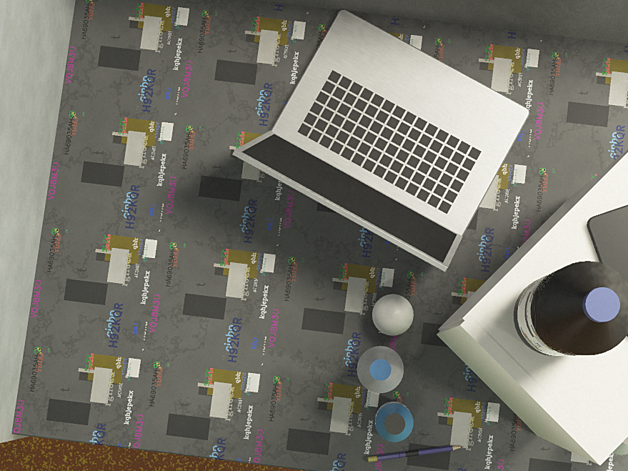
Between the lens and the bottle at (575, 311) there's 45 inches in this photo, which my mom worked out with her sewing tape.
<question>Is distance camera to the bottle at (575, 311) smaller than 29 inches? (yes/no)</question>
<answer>no</answer>
